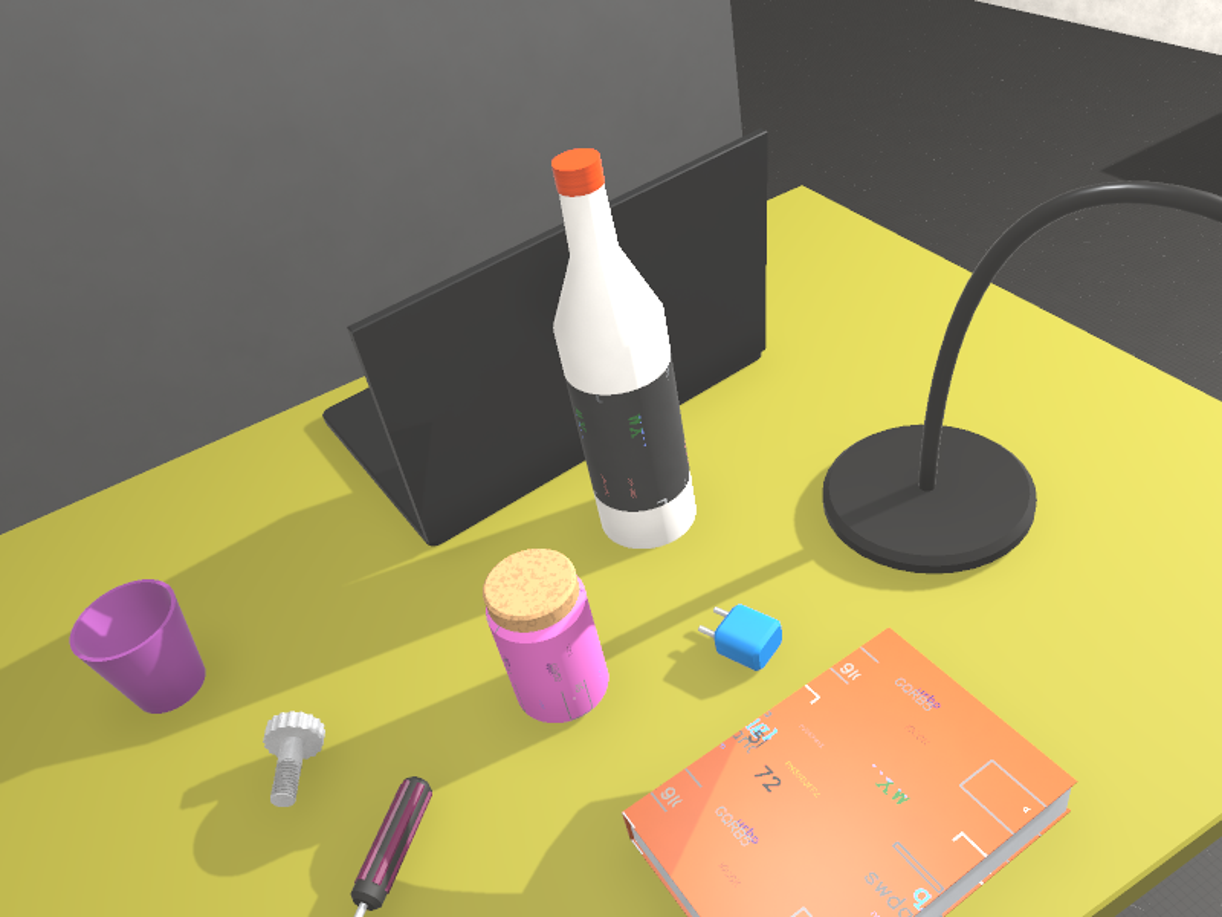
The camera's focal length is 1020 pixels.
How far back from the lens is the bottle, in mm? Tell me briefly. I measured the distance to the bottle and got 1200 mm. You said it's 1200 mm.
